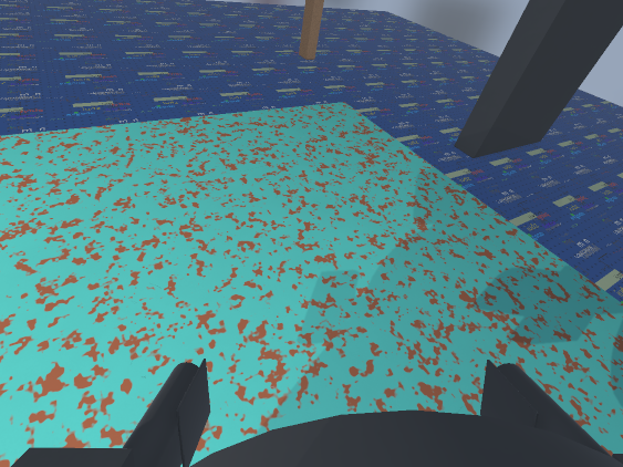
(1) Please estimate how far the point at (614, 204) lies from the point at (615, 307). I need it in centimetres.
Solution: Roughly 210.1 centimetres.
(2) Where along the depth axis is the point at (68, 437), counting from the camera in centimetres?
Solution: Roughly 13.9 centimetres.
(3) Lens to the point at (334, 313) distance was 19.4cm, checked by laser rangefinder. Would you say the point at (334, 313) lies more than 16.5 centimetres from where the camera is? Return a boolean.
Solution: True
